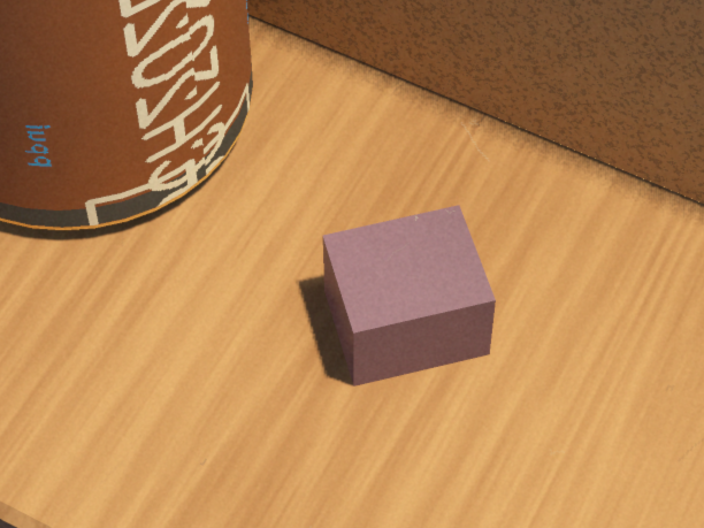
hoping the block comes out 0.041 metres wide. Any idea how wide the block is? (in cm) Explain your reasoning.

Depth ≈ 28.9 cm
Edges: (332, 312), (485, 276)
Apparent size = √((485 − 332)² + (312 − 276)²) = 157 px
Focal length ≈ 1730 px
Real size = depth × apparent size ÷ focal length = 28.9 × 157 ÷ 1730 = 2.6 cm
